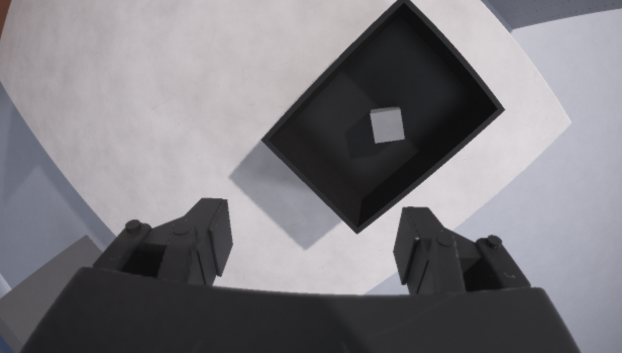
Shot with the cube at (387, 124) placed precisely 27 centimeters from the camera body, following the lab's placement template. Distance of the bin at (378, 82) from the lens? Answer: 28.4 centimeters
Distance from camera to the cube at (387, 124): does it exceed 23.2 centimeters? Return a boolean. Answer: true
